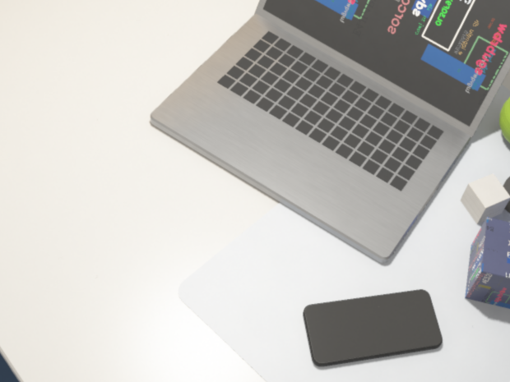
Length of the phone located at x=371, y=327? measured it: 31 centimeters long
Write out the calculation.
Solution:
True size = 31.0 cm (given)
Answer: 31.0 cm
